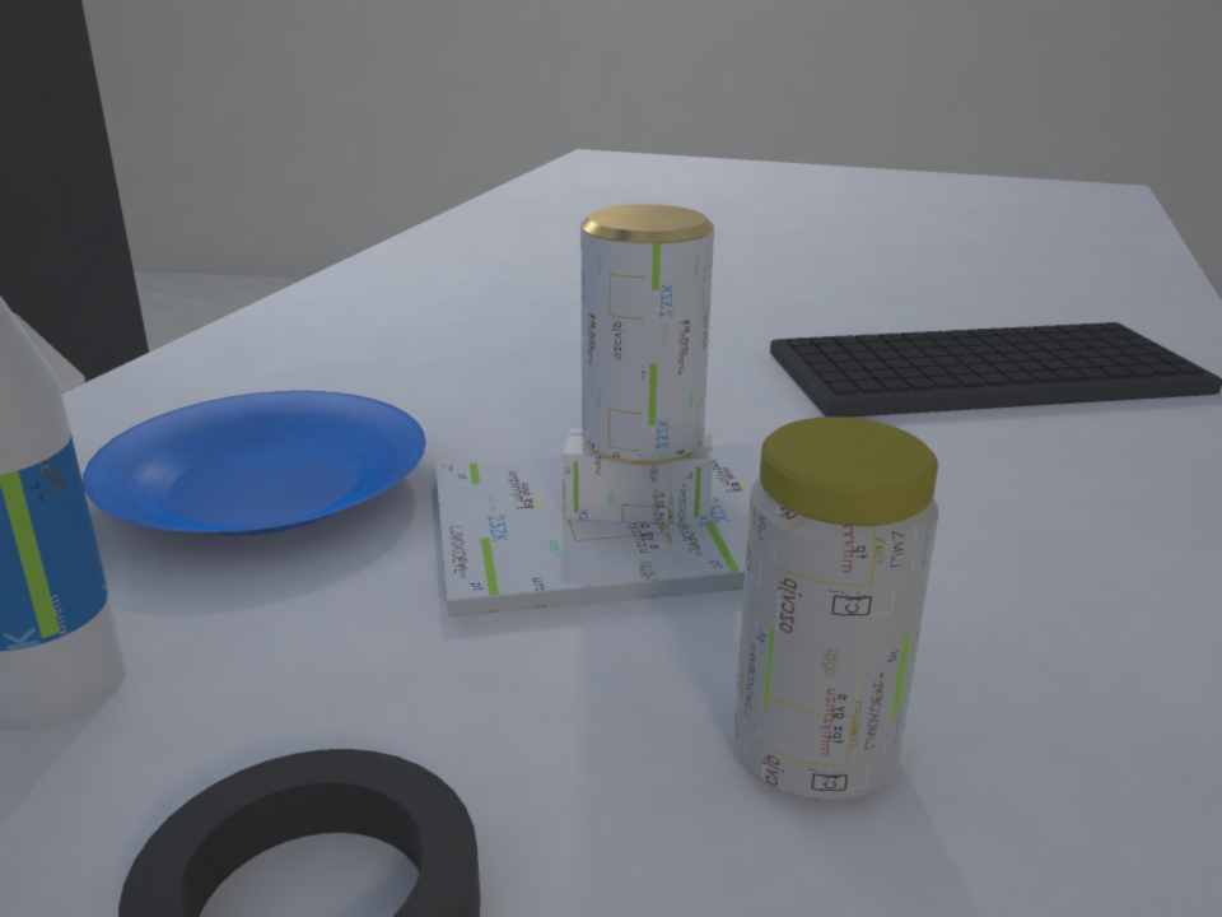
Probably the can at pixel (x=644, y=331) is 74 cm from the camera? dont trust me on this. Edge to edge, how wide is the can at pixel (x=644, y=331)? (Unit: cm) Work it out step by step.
Distance ~ 53.3 cm
Edges: (582, 334), (708, 334)
Apparent size = 708 - 582 = 126 px
Focal length ~ 1070 px
True size = distance * apparent size / focal length = 53.3 * 126 / 1070 = 6.3 cm
